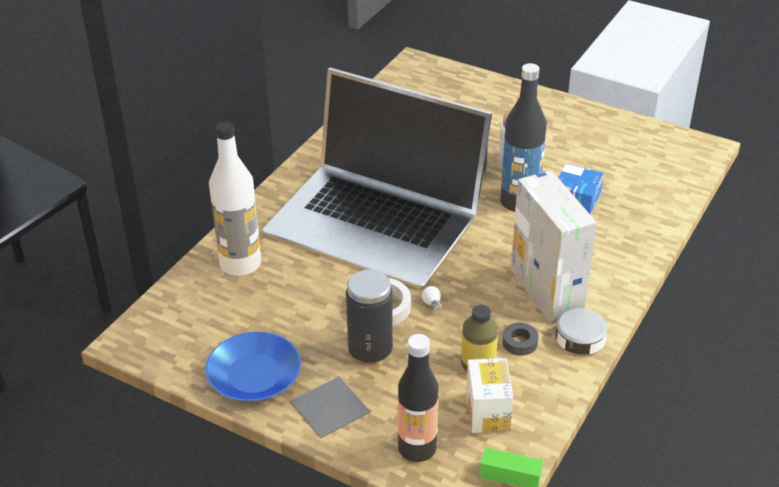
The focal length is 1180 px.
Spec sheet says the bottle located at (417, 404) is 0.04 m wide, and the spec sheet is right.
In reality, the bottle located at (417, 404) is 0.04 m wide.
